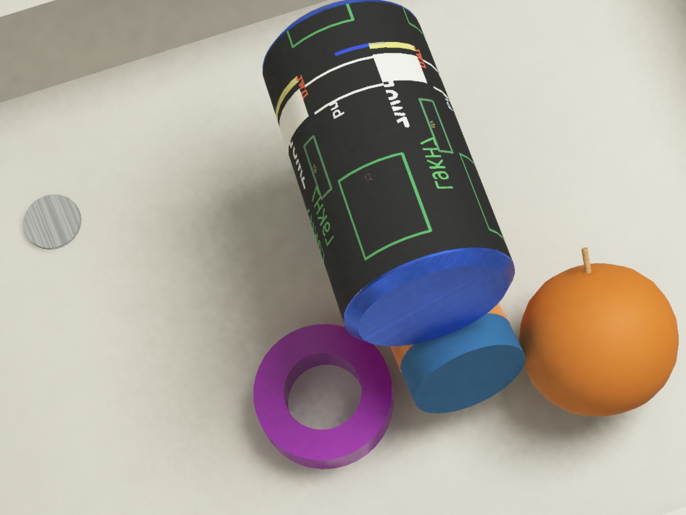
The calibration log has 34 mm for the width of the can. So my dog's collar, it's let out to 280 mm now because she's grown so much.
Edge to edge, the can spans 34 mm.
